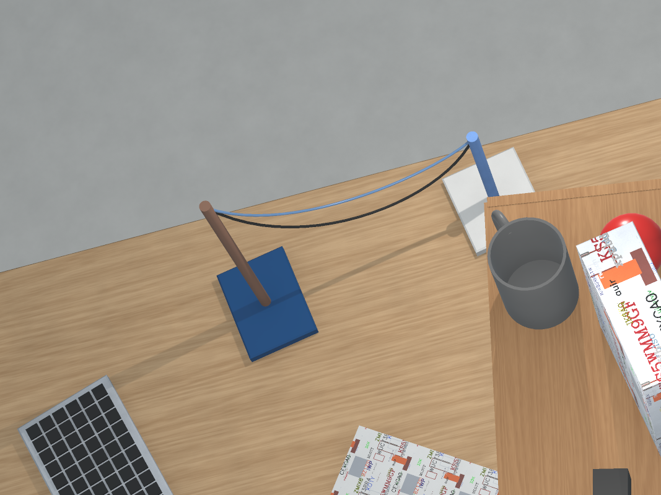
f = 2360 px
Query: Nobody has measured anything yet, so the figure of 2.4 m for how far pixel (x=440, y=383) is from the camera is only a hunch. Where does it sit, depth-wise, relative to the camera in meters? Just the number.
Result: 2.86
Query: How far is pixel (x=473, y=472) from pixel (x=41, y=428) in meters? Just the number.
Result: 0.55
